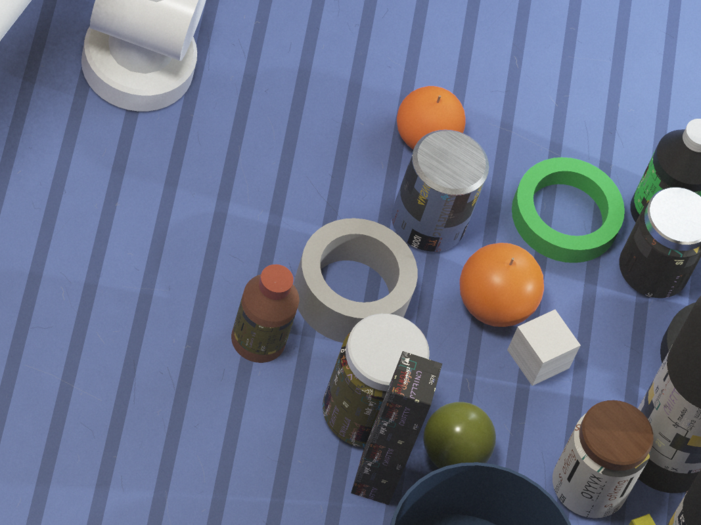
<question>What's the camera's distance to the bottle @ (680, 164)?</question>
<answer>Its depth is about 2.77 m.</answer>
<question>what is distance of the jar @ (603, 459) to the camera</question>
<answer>I'd estimate 2.58 m.</answer>
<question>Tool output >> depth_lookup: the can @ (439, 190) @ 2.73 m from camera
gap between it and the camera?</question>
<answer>The camera is 2.73 m from the can @ (439, 190).</answer>
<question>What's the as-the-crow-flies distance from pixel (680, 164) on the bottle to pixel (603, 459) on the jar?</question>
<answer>It comes to 0.34 m.</answer>
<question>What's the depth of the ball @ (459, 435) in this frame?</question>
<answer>2.64 m.</answer>
